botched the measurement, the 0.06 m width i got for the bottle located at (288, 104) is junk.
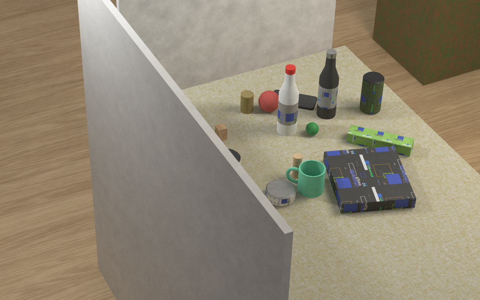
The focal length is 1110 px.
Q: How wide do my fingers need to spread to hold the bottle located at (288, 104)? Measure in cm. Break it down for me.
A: Depth: about 327.3 cm
Endpoints: (278, 99), (298, 100)
Apparent span = sqrt((298 - 278)^2 + (100 - 99)^2) = 20 px
True span = depth * apparent span / focal length = 327.3 * 20 / 1110 = 5.9 cm
